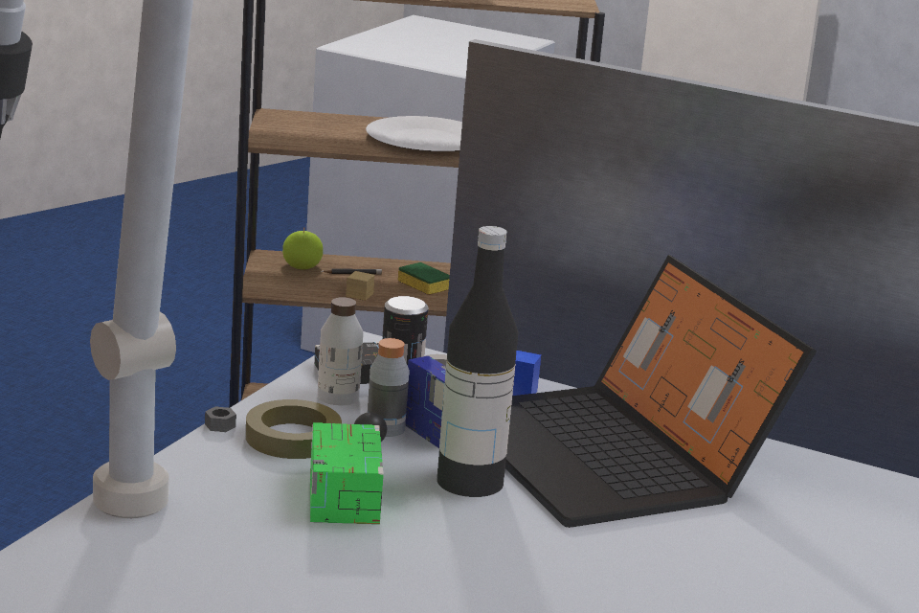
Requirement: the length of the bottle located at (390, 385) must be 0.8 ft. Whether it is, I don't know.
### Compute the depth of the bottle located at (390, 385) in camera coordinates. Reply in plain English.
Around 7 ft.

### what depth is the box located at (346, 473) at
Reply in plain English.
I'd say 6.3 ft.

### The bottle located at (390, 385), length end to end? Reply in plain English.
Looks like 0.3 ft.

